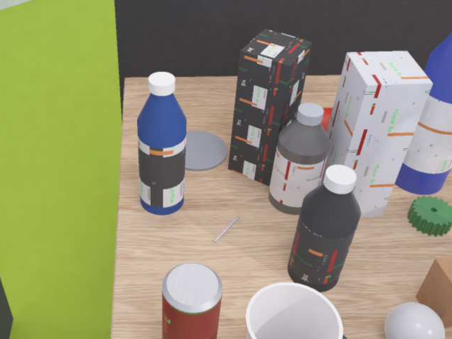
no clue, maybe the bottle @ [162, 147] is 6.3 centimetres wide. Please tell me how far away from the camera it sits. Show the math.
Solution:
Physical span: about 5.7 cm
Opposite edges: (138, 143), (185, 143)
Span in the image = 185 - 138 = 47 px
Focal length: about 540 px
Distance from the camera = focal length * physical span / span in the image = 540 * 5.7 / 47 = 65.5 cm
